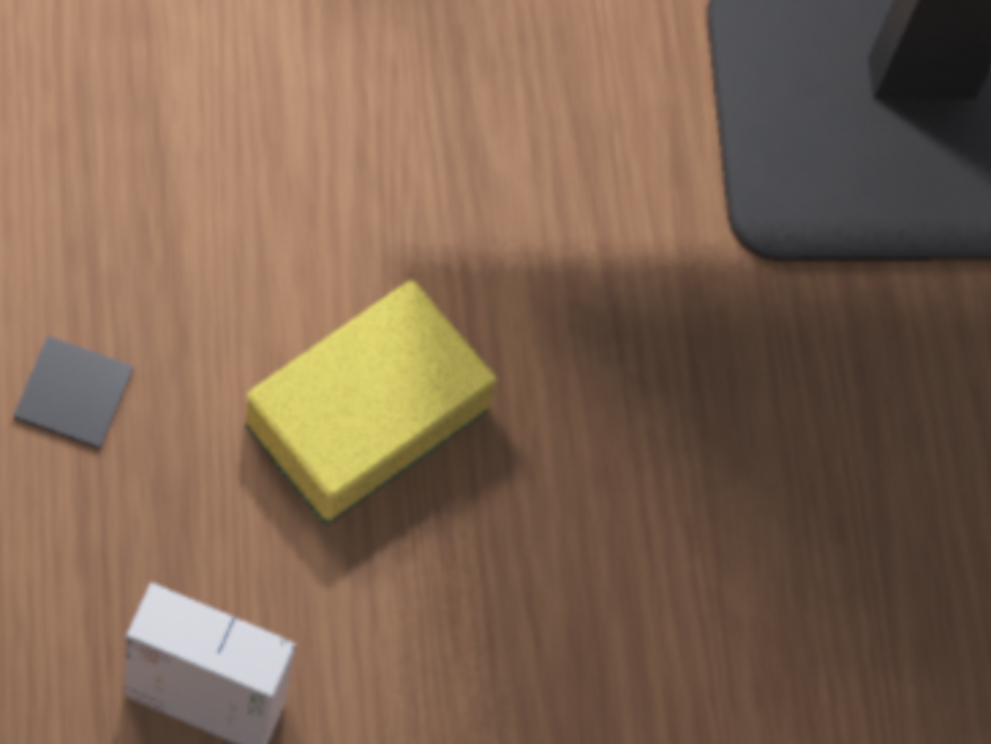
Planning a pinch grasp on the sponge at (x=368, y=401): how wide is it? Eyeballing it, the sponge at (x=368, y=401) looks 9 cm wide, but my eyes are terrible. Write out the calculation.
Distance ≈ 169.3 cm
Endpoints: (324, 338), (413, 462)
Apparent size = √((413 − 324)² + (462 − 338)²) = 153 px
Focal length ≈ 3410 px
Actual size = distance × apparent size / focal length = 169.3 × 153 / 3410 = 7.6 cm
